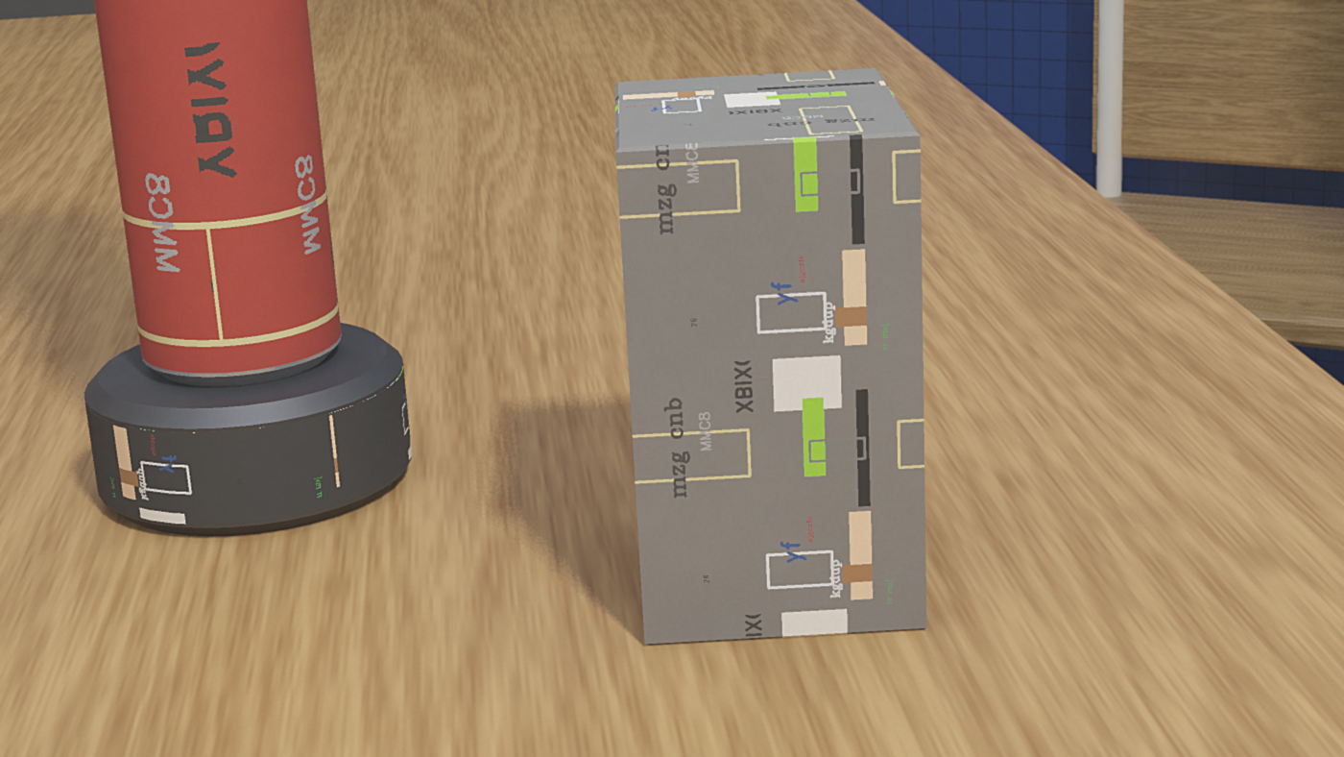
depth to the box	0.461 metres
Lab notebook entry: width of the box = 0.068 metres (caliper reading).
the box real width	0.068 metres
